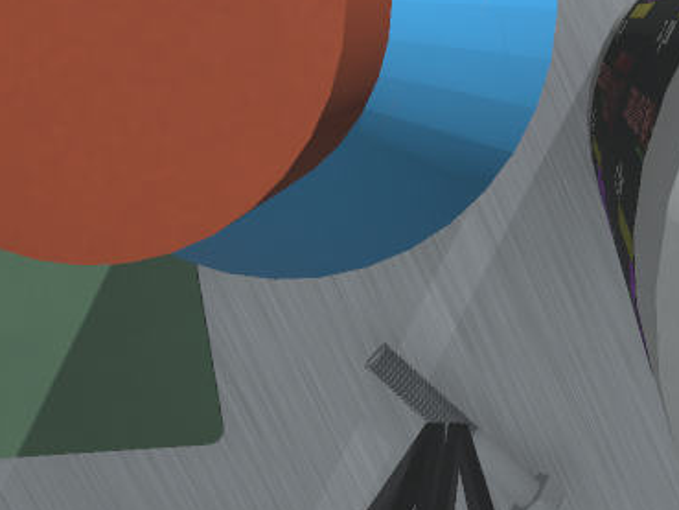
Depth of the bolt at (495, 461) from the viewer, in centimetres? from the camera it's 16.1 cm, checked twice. 16.1 cm.
